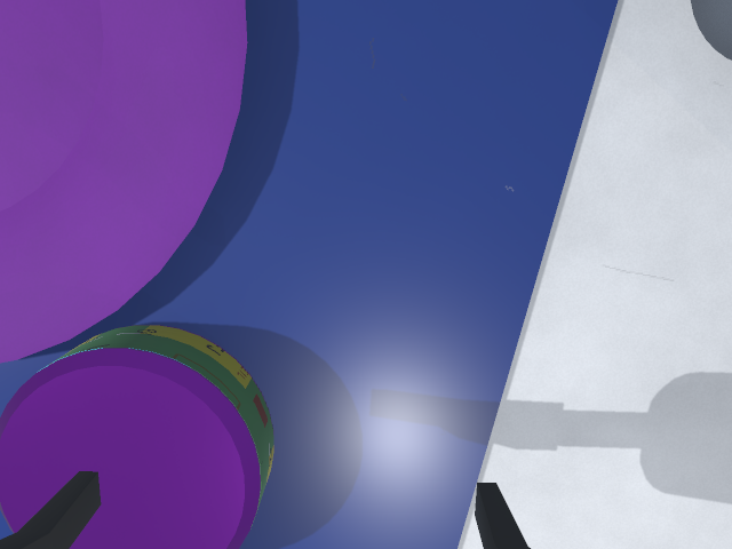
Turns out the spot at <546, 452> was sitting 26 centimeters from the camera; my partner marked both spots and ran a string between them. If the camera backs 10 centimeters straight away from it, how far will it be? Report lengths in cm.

36

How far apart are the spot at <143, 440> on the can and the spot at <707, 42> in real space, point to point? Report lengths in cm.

25.6

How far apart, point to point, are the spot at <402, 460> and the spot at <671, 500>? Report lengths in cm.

12

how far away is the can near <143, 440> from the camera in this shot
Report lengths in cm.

21.4

